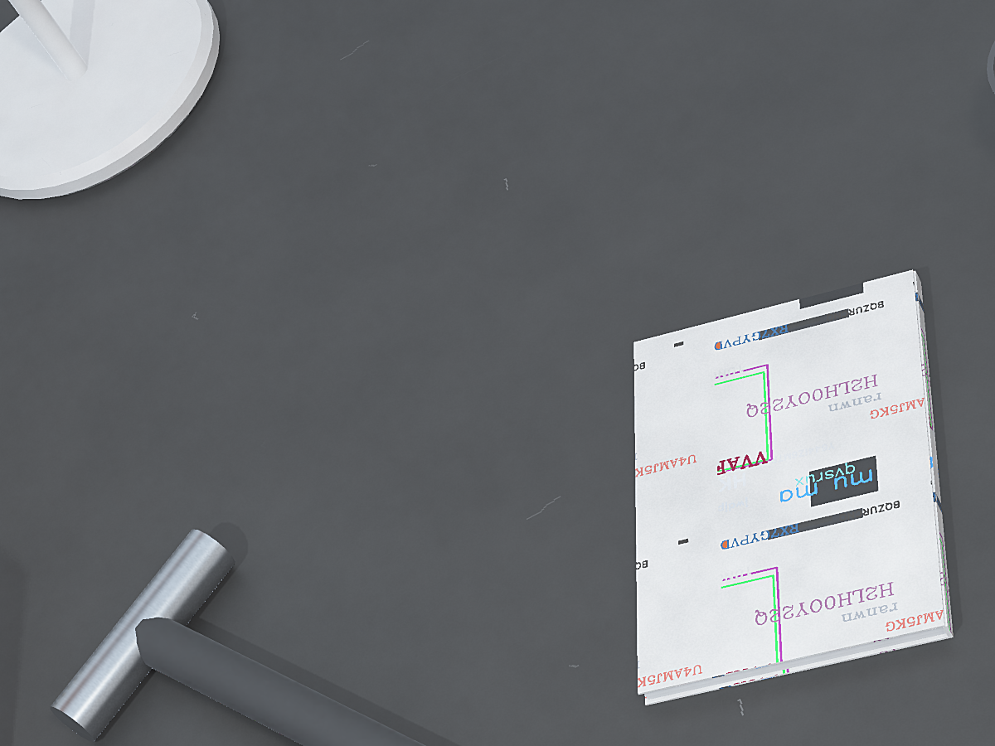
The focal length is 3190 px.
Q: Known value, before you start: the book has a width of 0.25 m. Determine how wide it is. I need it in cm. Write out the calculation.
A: Physical size = 25.0 cm (from the question)
So the width is 25.0 cm.
